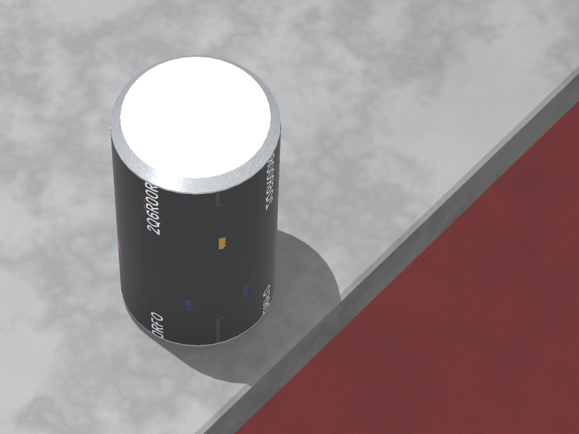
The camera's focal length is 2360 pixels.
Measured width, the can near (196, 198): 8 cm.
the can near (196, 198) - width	8 cm
